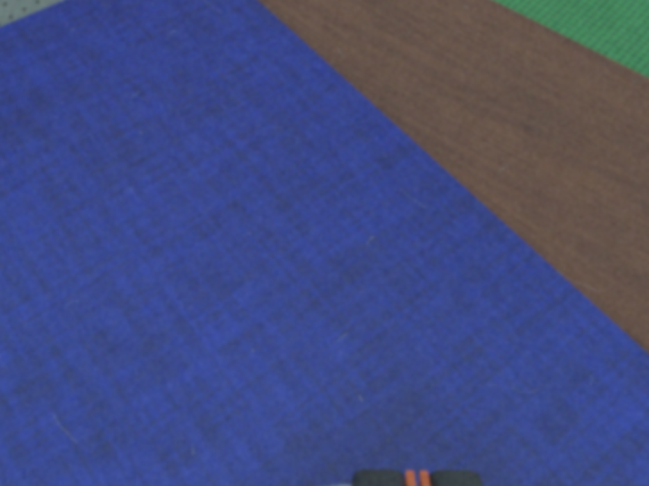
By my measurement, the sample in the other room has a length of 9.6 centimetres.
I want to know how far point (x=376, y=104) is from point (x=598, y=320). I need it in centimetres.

The Euclidean distance from point (x=376, y=104) to point (x=598, y=320) measures 14.7 centimetres.

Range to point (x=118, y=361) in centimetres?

The distance from the camera to point (x=118, y=361) is 28 centimetres.

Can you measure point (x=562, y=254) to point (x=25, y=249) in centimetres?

A straight line from point (x=562, y=254) to point (x=25, y=249) would be 22.7 centimetres long.

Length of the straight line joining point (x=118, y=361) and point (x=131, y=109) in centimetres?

Measured point to point, point (x=118, y=361) and point (x=131, y=109) are 13.2 centimetres apart.

